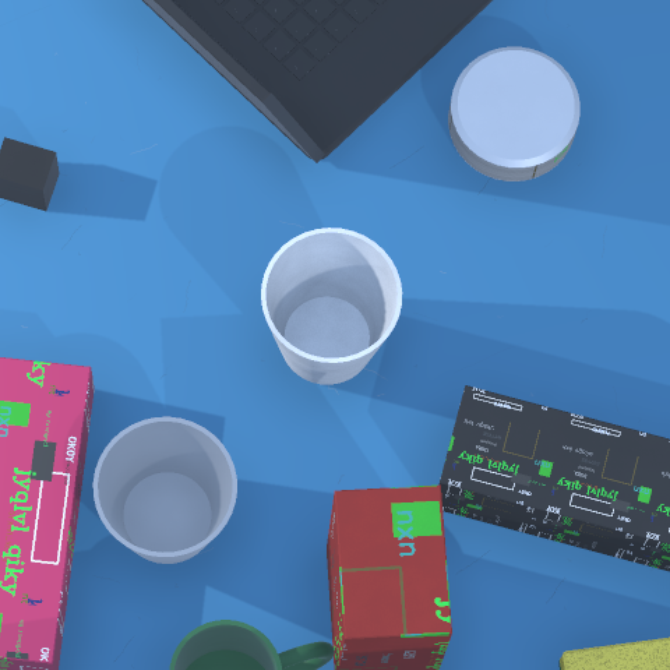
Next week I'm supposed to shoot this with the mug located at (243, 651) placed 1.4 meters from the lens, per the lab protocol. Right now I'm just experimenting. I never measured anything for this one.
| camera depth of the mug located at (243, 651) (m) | 1.98 |
